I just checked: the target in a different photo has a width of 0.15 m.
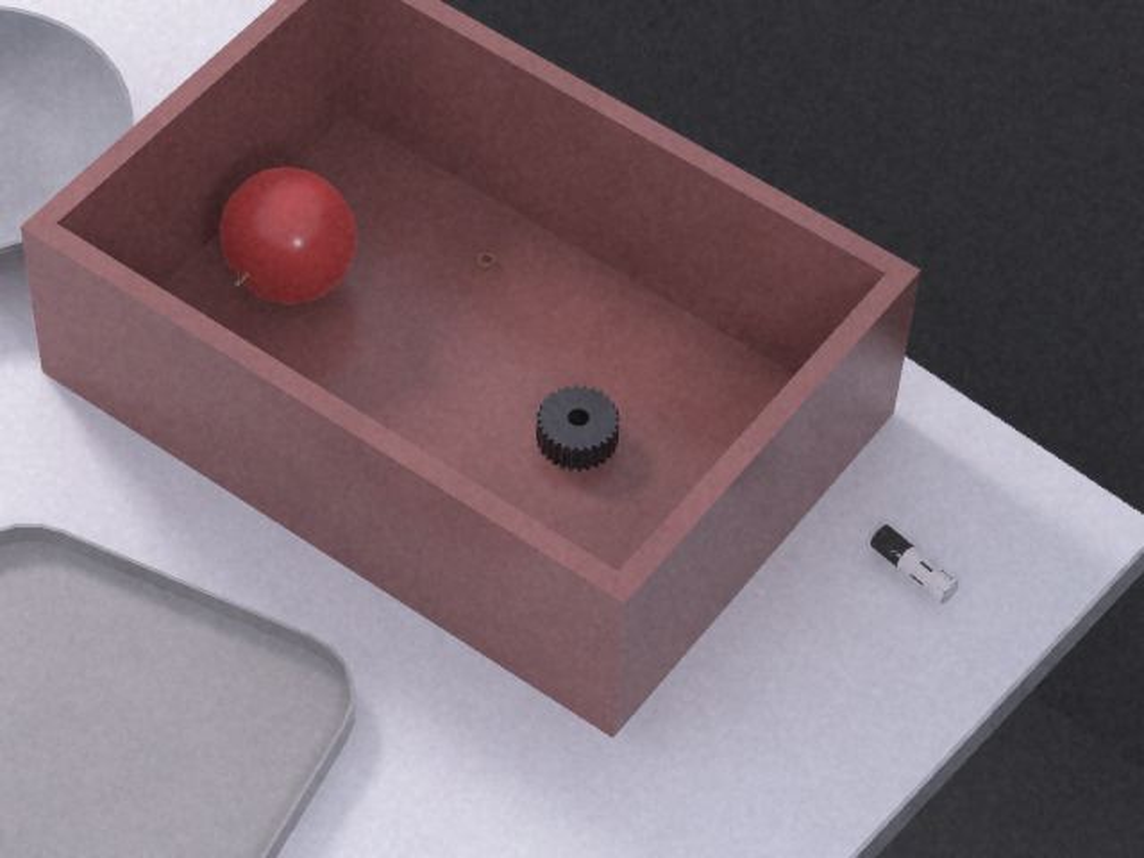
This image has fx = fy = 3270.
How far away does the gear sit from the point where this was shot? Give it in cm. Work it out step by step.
Real size ≈ 4.3 cm
Endpoints: (537, 428), (617, 428)
Size in pixels = 617 - 537 = 80 px
Depth = focal length * real size / size in pixels = 3270 * 4.3 / 80 = 175.8 cm
